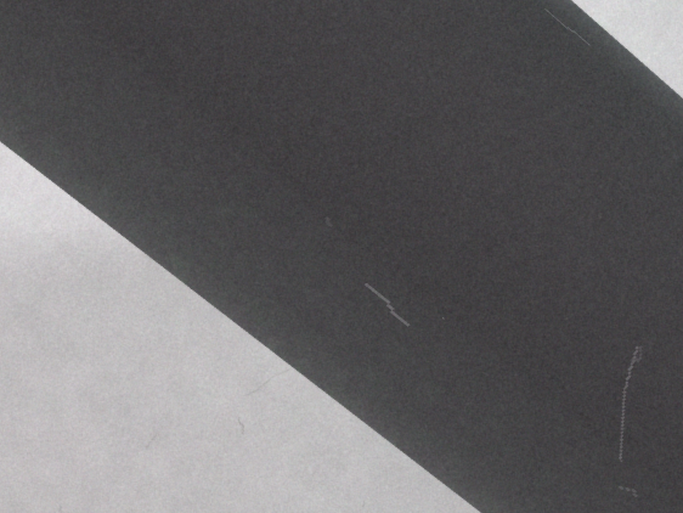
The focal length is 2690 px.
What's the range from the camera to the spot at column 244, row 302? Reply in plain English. 288 mm, roughly.
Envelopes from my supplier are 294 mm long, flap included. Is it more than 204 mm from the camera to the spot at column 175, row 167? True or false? true
